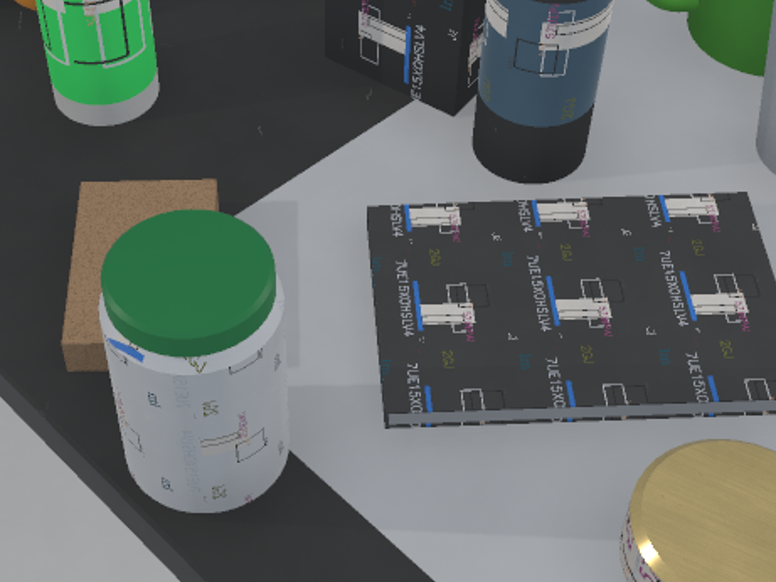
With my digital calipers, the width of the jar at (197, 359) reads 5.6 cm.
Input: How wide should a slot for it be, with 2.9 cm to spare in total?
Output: 8.5 cm
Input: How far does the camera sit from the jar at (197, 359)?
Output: 44.5 cm
